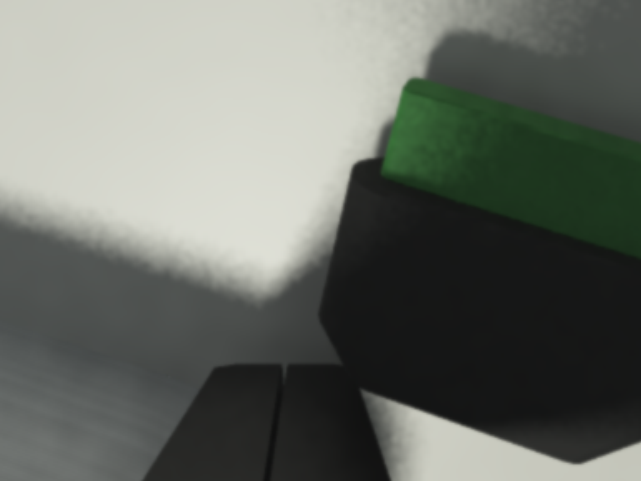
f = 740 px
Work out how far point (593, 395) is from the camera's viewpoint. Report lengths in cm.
6.9
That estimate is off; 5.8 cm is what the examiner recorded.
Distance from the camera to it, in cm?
5.8
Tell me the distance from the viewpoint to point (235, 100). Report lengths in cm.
6.4
